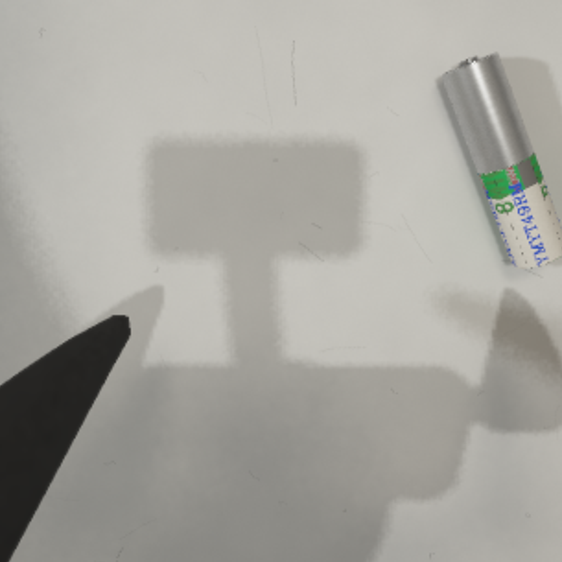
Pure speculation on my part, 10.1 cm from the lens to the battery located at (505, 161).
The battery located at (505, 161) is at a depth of 19 cm.
